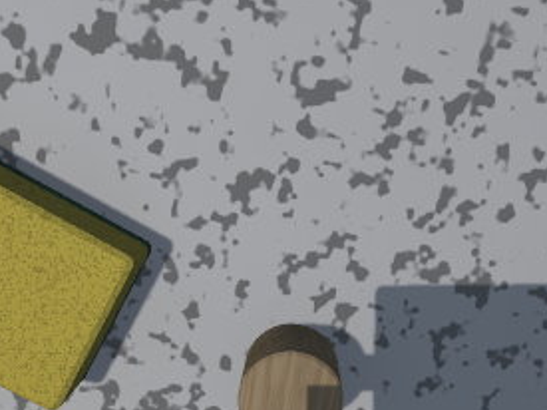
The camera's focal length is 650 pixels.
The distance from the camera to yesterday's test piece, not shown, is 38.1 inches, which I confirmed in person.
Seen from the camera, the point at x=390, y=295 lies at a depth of 9.9 inches.
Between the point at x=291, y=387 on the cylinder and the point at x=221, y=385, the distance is 1.9 inches.
